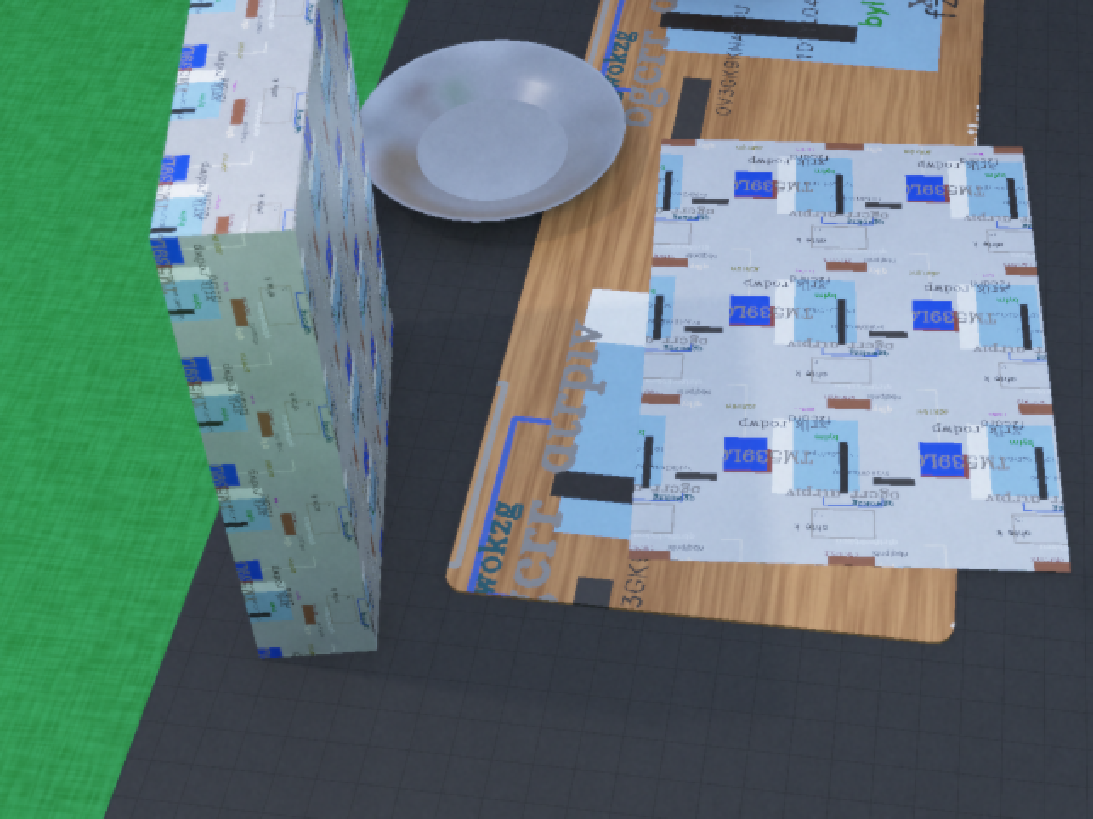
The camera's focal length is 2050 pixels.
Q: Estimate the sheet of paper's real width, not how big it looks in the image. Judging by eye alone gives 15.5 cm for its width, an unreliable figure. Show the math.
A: Distance from the camera ≈ 107.1 cm
Edges: (647, 347), (1046, 359)
Size in pixels = √((1046 - 647)² + (359 - 347)²) = 399 px
Physical size = distance from the camera · size in pixels / focal length = 107.1 · 399 / 2050 = 20.8 cm
